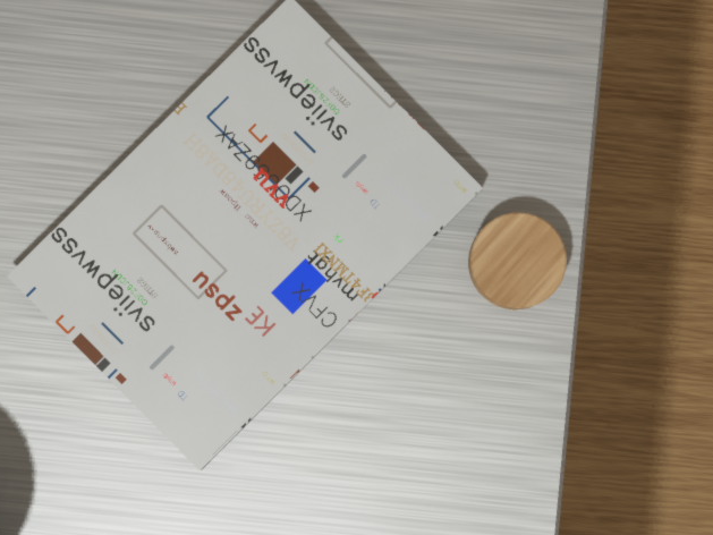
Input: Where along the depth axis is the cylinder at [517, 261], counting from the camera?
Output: about 110.4 centimetres
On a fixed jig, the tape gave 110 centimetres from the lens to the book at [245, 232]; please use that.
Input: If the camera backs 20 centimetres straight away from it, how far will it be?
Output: 130 centimetres
